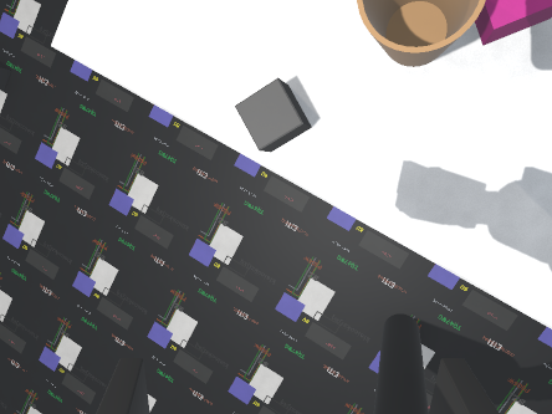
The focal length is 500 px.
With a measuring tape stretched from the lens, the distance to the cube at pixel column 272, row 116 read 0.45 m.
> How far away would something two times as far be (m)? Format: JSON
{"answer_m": 0.9}
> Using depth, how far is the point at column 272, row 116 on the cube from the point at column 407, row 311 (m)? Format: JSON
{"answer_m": 1.344}
